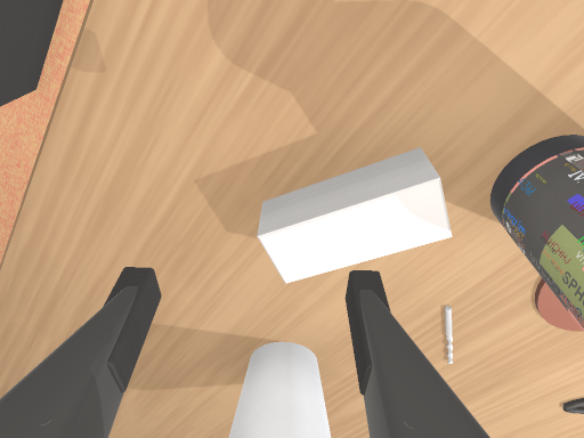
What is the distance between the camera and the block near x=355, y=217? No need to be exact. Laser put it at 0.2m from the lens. That's given as 0.2m.
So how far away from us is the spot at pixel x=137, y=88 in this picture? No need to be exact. 0.2m from the camera.
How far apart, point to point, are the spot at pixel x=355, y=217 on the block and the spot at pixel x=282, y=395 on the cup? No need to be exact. I get 0.17m.
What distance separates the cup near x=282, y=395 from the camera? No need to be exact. That's 0.29m.
